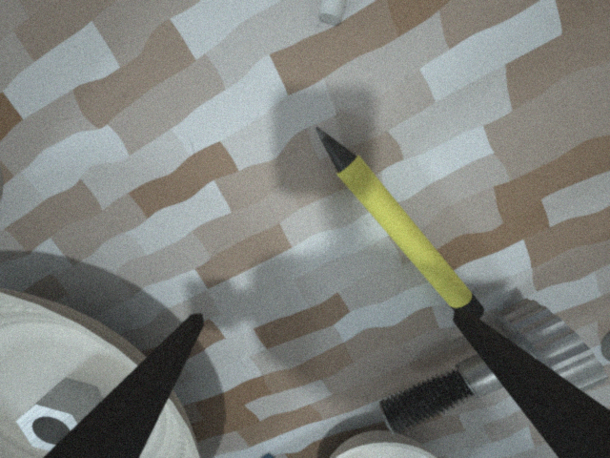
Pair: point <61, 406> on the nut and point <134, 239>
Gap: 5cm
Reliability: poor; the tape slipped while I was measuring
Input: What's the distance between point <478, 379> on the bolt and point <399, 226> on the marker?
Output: 7.9cm.
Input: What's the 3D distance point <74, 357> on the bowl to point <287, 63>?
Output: 18.9cm.
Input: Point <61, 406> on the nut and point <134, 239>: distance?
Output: 9.9cm.
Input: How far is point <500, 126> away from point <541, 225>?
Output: 5.2cm.
